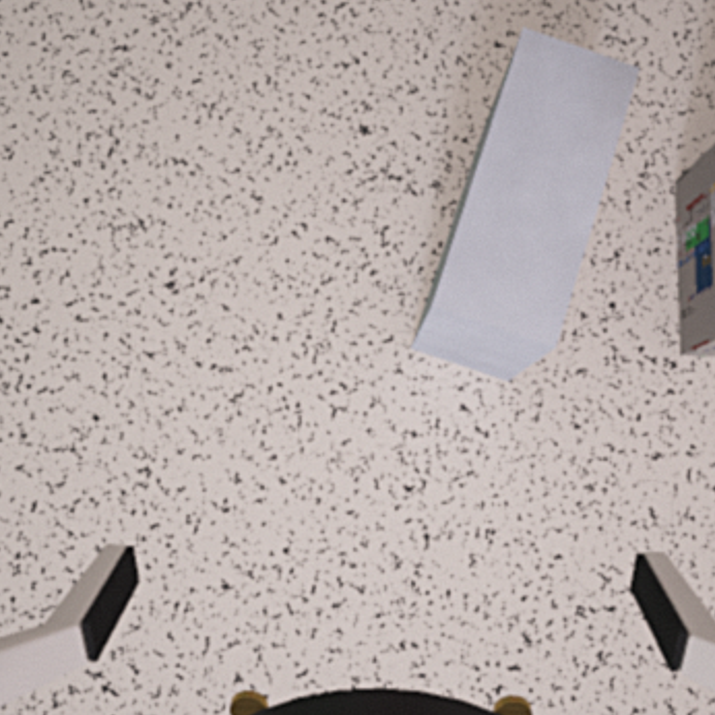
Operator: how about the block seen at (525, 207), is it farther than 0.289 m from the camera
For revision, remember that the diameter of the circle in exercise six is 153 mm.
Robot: No.
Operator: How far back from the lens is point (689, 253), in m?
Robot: 0.307 m.
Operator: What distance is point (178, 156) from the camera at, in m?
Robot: 0.321 m.
